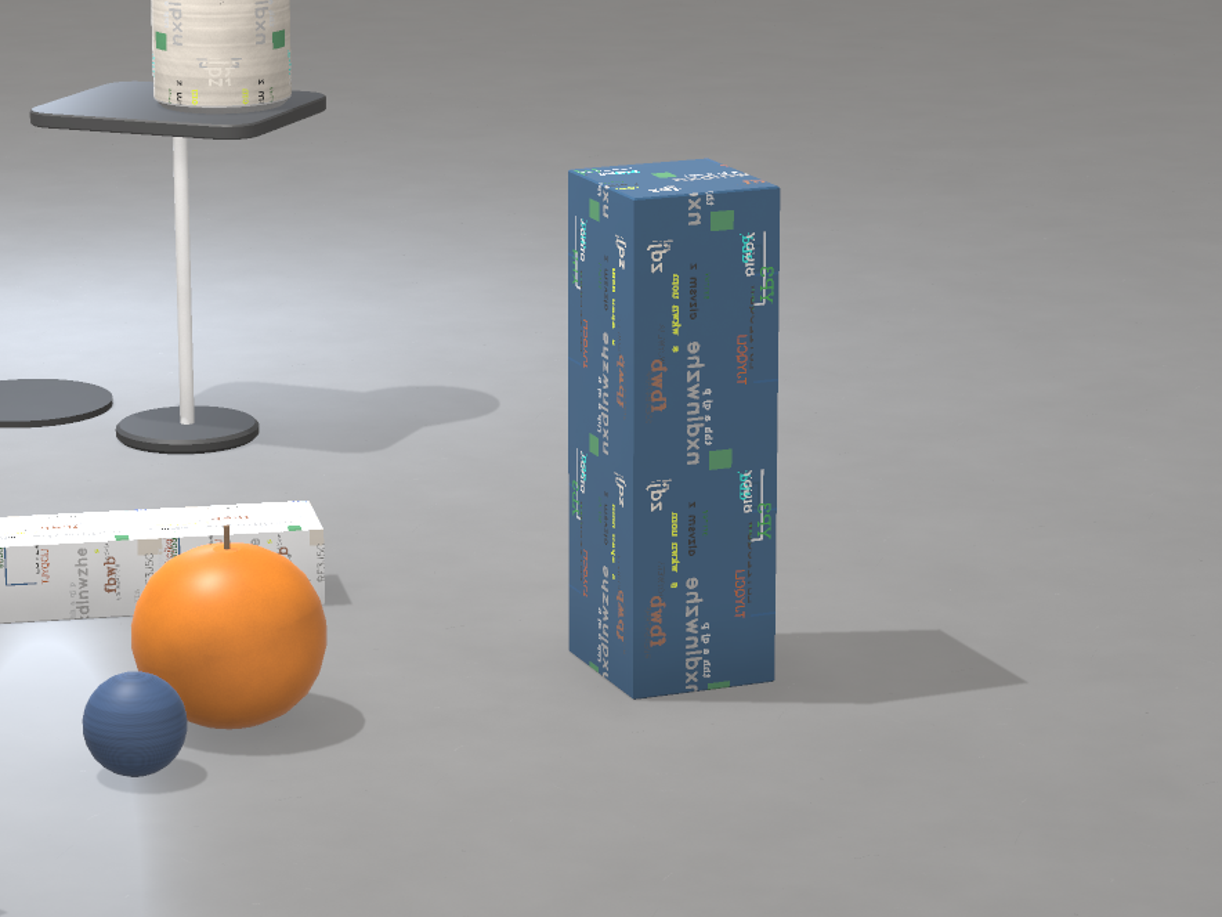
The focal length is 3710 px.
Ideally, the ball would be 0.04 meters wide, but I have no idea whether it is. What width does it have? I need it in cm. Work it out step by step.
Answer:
Distance from the camera: about 149.9 cm
Edge pixels: (83, 724), (185, 724)
Apparent size = 185 - 83 = 102 px
Real size = distance from the camera * apparent size / focal length = 149.9 * 102 / 3710 = 4.1 cm
